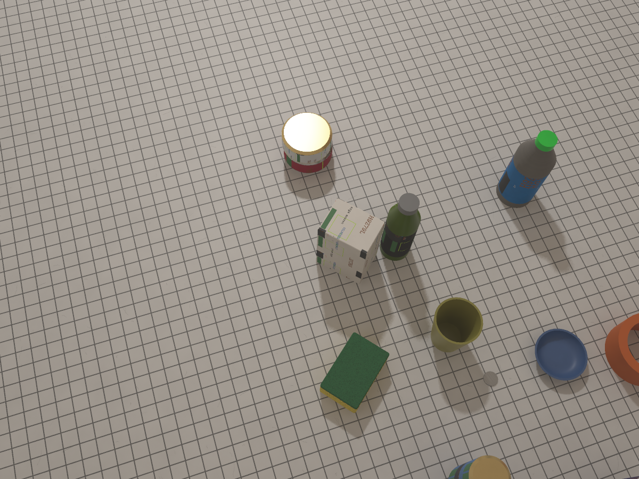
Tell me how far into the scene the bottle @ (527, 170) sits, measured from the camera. 100.8cm.
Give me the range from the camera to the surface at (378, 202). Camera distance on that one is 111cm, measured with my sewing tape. 111cm.
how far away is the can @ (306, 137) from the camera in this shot 107.7cm.
